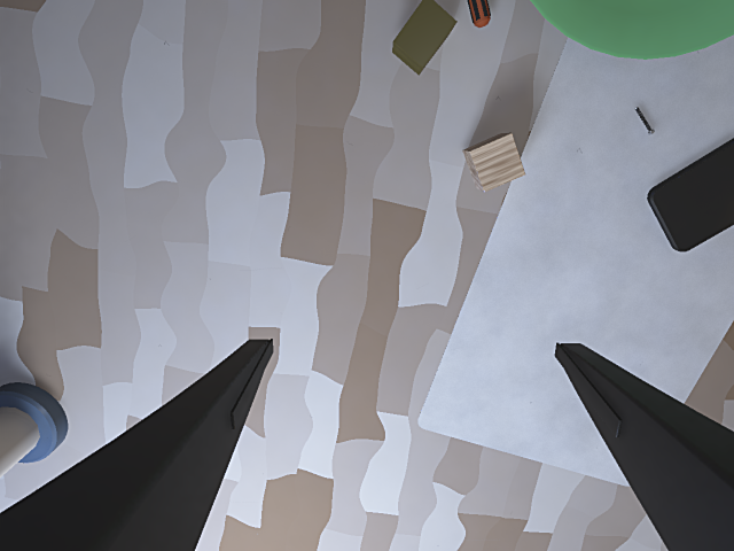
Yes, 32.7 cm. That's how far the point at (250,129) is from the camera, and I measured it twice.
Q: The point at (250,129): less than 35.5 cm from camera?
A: Yes
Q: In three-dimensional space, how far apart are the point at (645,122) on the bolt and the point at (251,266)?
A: Straight line: 30.8 cm.
